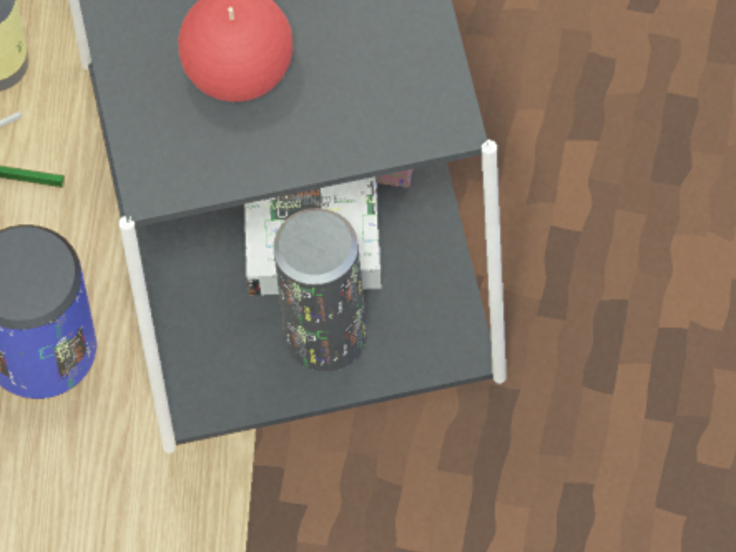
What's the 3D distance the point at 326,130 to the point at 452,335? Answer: 31 centimeters
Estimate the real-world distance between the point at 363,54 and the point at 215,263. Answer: 32 centimeters
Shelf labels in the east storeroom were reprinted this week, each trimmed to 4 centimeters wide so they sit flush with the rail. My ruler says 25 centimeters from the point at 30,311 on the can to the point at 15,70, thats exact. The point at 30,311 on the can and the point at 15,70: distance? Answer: 25 centimeters
